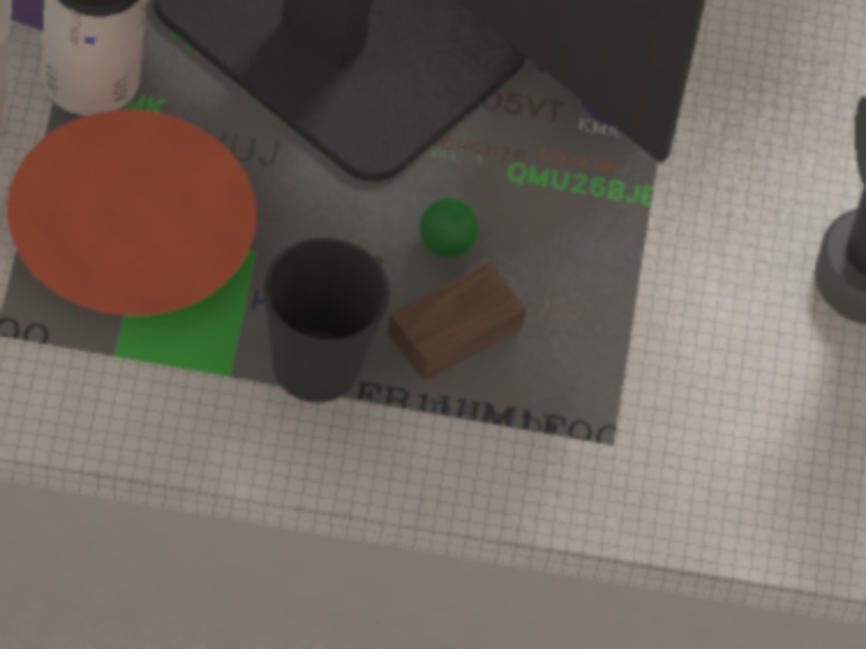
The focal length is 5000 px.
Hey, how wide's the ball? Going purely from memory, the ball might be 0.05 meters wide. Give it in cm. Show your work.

Depth ≈ 330.6 cm
Edge pixels: (419, 228), (476, 228)
Size in pixels = 476 - 419 = 57 px
Real size = depth * size in pixels / focal length = 330.6 * 57 / 5000 = 3.8 cm
